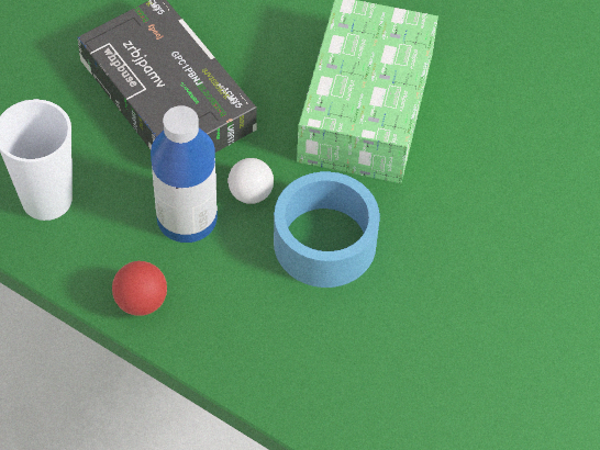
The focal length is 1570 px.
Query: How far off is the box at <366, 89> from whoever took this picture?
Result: 4.9 ft
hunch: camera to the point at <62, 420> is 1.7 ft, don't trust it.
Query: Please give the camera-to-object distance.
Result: 7.5 ft
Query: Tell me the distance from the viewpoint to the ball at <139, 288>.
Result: 4.5 ft
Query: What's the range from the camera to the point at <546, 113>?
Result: 5.1 ft
